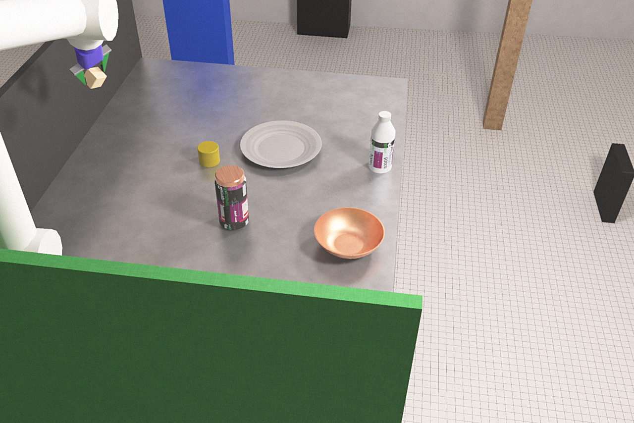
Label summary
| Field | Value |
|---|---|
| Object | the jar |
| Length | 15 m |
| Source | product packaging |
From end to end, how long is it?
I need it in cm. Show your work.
15 m can't be right, so I'll go by the picture.
Distance from the camera ≈ 147.1 cm
Edges: (229, 165), (234, 229)
Apparent size = √((234 − 229)² + (229 − 165)²) = 64 px
Focal length ≈ 650 px
Physical size = distance from the camera × apparent size / focal length = 147.1 × 64 / 650 = 14.5 cm
